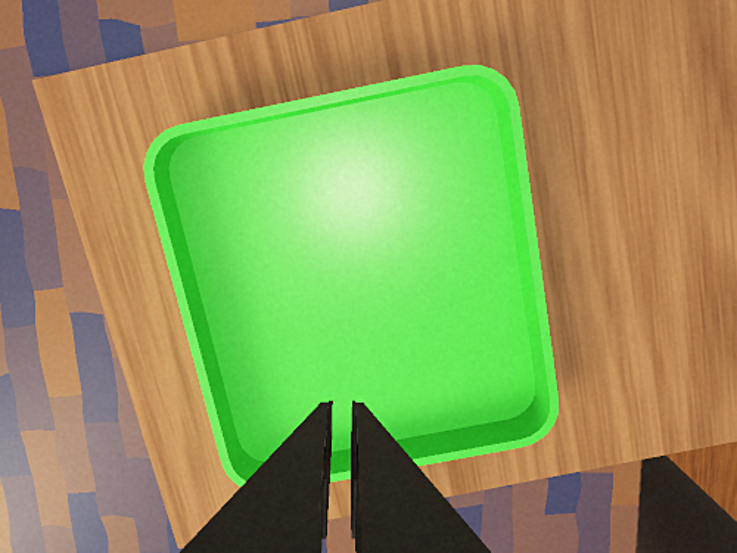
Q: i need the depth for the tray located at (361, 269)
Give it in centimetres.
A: approximately 28.9 cm
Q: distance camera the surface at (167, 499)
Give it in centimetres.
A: approximately 31.9 cm
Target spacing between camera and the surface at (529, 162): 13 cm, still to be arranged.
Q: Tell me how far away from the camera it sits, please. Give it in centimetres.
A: approximately 28.3 cm
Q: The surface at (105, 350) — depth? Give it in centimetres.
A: approximately 30 cm
